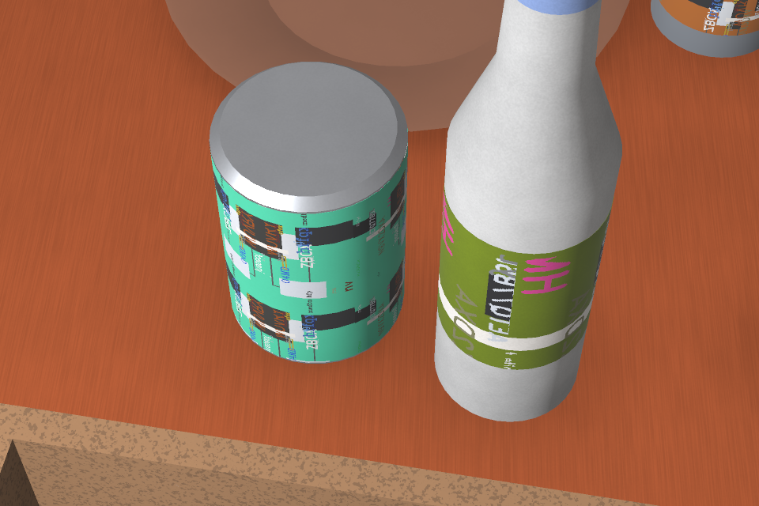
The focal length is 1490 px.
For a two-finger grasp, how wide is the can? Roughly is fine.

Maybe 0.07m.

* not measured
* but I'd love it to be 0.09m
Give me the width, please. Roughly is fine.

That'd be about 0.07m.

